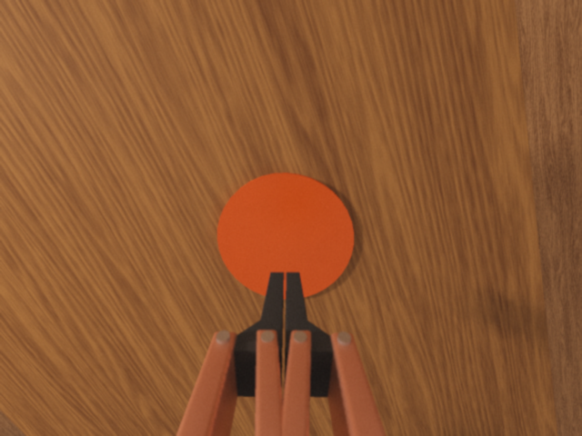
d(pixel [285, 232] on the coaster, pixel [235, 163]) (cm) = 5.9
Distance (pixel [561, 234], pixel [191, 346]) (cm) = 123.1
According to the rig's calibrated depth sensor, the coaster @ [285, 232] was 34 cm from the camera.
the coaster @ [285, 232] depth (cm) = 34
